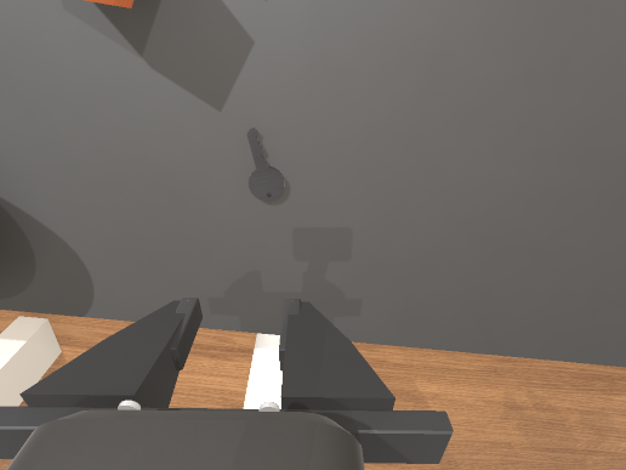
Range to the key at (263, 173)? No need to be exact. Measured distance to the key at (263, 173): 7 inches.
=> 7 inches.
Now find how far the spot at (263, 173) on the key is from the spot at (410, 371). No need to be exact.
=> 44 inches.
